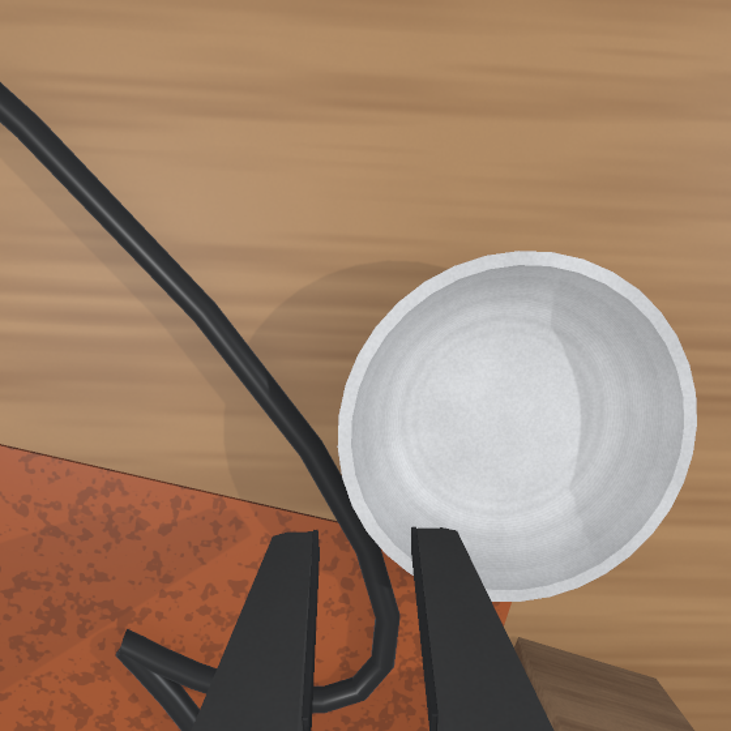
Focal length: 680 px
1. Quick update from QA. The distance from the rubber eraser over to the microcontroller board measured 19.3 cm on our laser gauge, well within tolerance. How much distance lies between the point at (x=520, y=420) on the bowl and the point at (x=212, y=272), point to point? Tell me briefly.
~8.3 cm
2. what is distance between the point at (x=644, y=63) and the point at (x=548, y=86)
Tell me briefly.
Around 2.3 cm, point to point.
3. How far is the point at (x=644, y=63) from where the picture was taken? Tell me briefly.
15.8 cm or so.
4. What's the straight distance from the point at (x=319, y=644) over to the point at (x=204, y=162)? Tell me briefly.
Around 12.6 cm, point to point.
